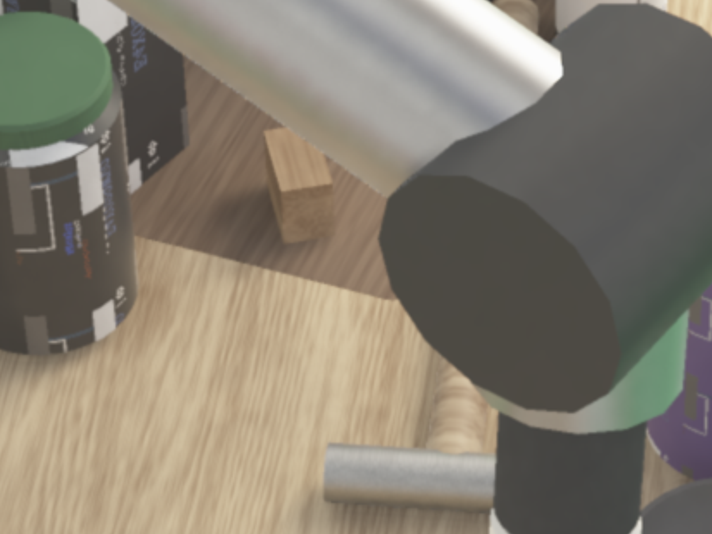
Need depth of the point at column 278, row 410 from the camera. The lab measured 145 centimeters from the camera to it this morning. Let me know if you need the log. 145 centimeters
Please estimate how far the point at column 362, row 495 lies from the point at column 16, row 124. 18 centimeters
